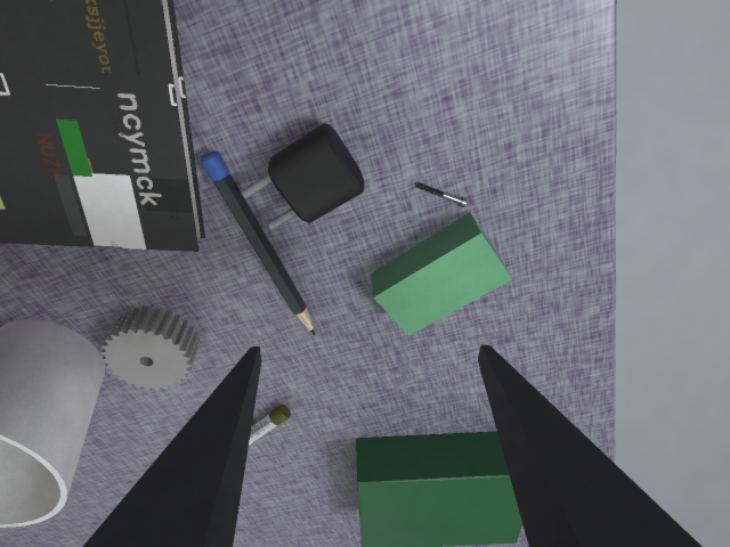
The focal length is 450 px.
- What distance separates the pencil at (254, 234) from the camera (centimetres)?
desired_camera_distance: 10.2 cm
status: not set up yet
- 21.6 cm
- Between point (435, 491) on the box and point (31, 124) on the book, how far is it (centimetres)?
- 30.5 cm
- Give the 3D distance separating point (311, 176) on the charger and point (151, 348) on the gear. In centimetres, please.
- 13.6 cm
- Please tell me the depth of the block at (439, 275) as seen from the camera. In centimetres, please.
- 22 cm
